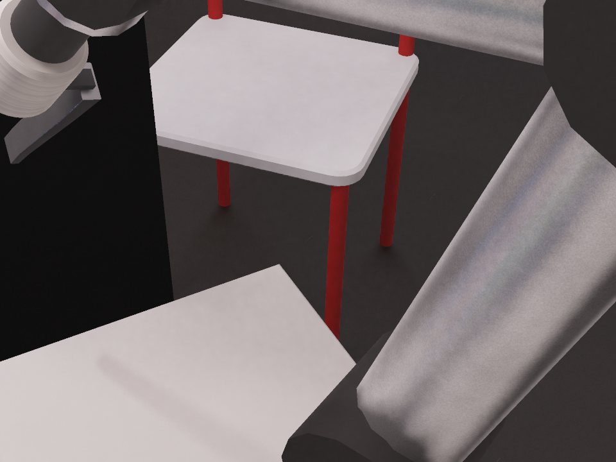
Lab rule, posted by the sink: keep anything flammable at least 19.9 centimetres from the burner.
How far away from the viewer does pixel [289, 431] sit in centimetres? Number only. 67.7
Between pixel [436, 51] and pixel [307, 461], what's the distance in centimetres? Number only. 220.6
